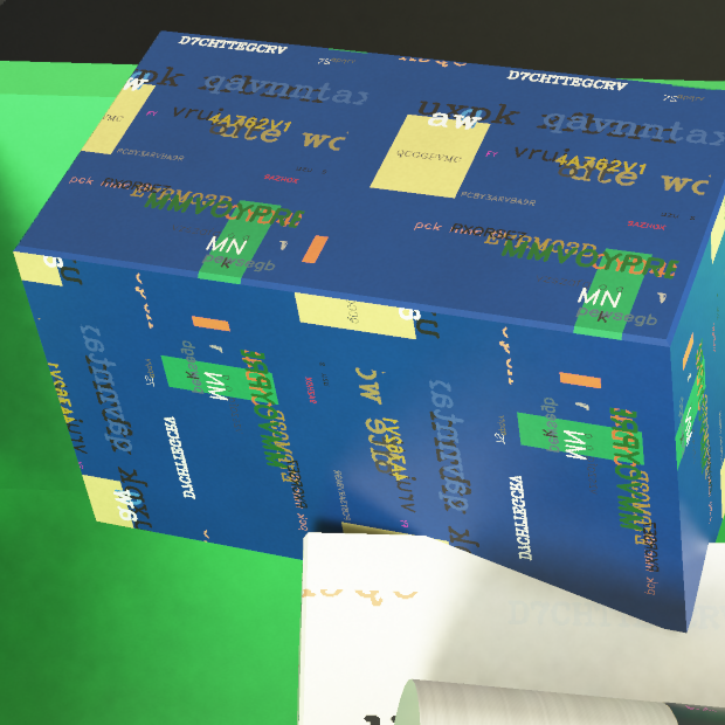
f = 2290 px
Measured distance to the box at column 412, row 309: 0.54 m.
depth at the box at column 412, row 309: 0.54 m.
